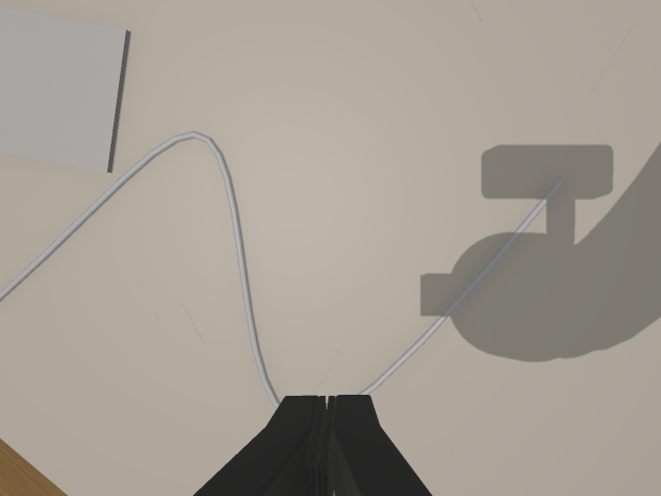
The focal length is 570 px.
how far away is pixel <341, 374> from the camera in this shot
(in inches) The distance between the lens and pixel <341, 374> is 16 in.
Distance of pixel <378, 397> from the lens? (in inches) The camera is separated from pixel <378, 397> by 16 in.
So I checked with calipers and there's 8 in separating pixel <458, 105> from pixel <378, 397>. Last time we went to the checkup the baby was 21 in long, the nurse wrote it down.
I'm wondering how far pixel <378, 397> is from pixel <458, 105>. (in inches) Pixel <458, 105> and pixel <378, 397> are 8 in apart.
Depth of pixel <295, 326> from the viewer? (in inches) The depth of pixel <295, 326> is 16 in.
